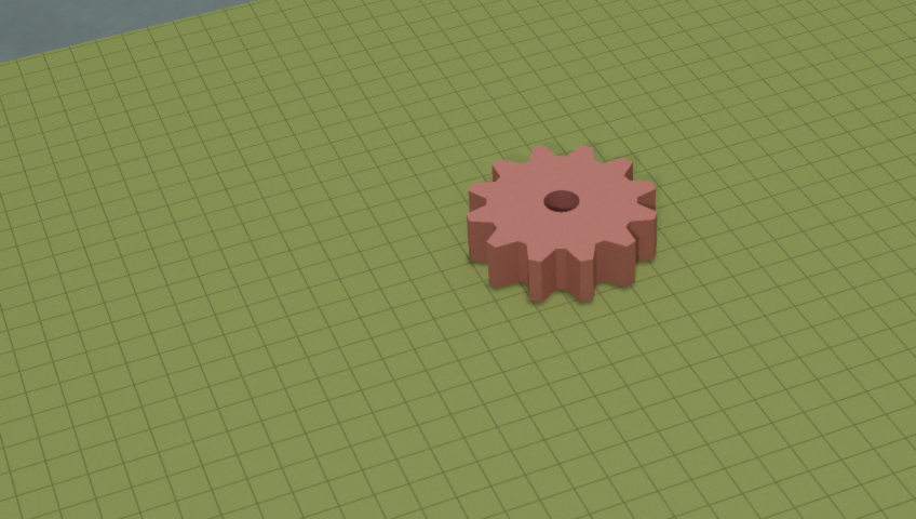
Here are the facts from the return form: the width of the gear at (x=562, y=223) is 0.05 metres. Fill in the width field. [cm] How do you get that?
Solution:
True size = 5.0 cm (your figure)
Answer: 5.0 cm
